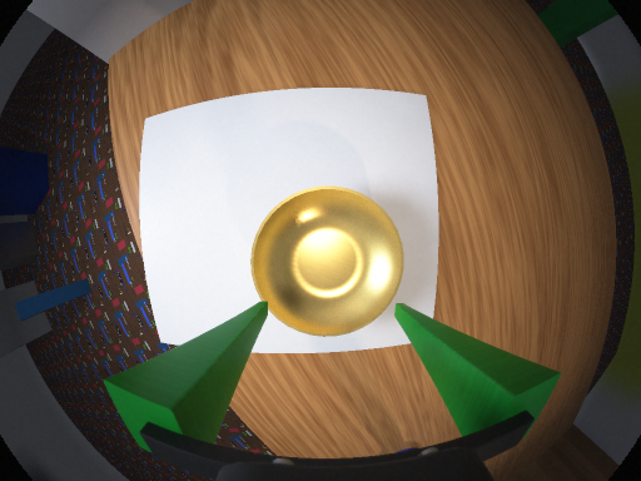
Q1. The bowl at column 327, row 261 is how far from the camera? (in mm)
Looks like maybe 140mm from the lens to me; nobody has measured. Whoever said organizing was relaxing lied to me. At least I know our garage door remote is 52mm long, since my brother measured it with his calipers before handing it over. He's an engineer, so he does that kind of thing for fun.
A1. approximately 251mm

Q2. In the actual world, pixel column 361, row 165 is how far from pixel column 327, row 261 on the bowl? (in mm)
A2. approximately 111mm

